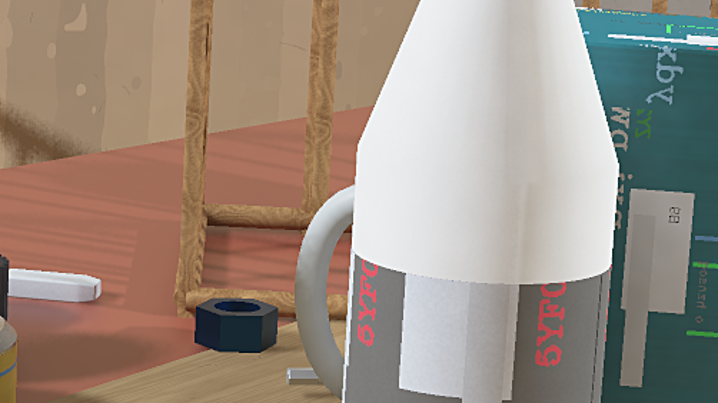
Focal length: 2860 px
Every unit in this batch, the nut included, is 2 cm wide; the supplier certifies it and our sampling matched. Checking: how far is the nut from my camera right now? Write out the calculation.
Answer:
Real span ≈ 2.0 cm (given)
Edge pixels: (195, 324), (276, 327)
Apparent span = √((276 - 195)² + (327 - 324)²) = 81 px
Distance = focal length × real span / apparent span = 2860 × 2.0 / 81 = 70.6 cm
